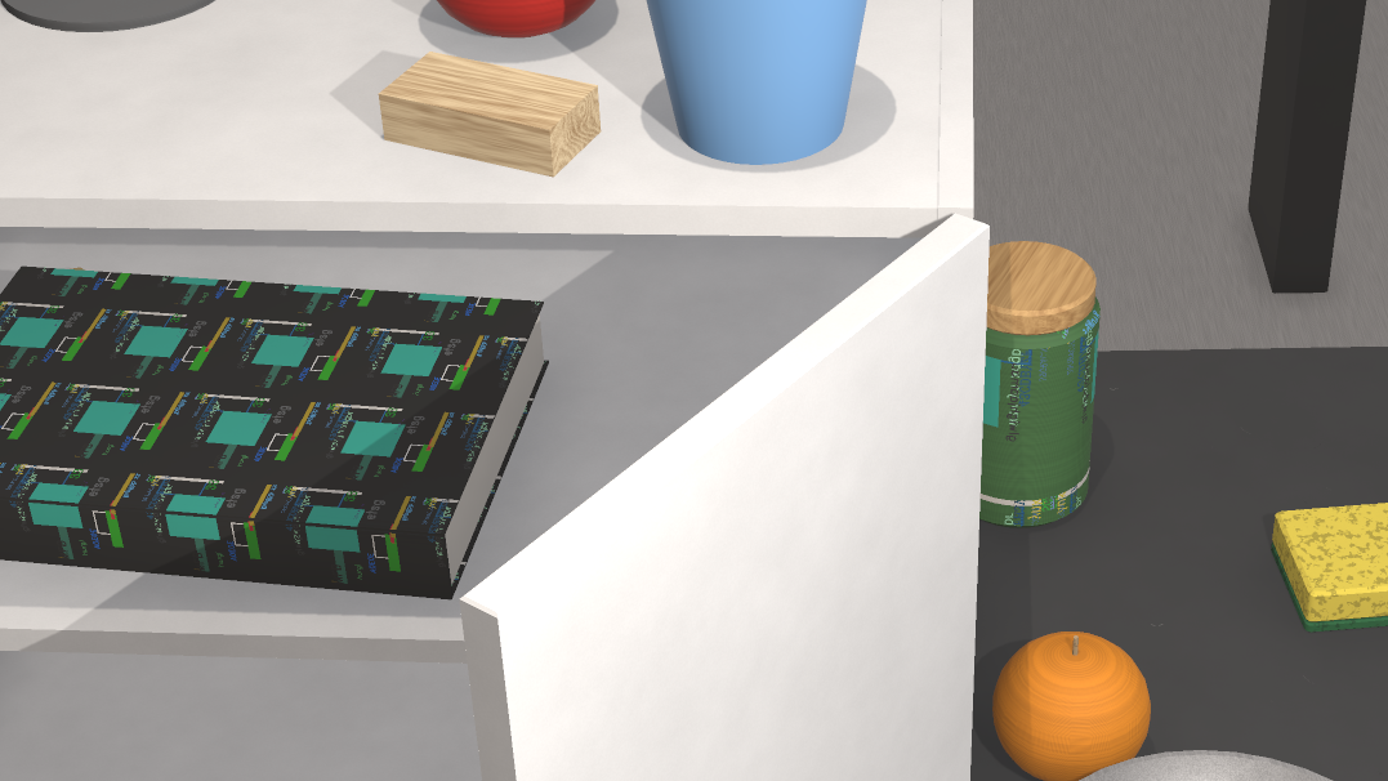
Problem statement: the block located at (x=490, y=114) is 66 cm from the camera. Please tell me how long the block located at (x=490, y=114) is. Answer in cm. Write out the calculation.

Distance from the camera: about 66.0 cm (from the question)
Opposite edges: (381, 91), (595, 135)
Apparent size = sqrt((595 - 381)^2 + (135 - 91)^2) = 218 px
Focal length: about 2460 px
True size = distance from the camera * apparent size / focal length = 66.0 * 218 / 2460 = 5.8 cm
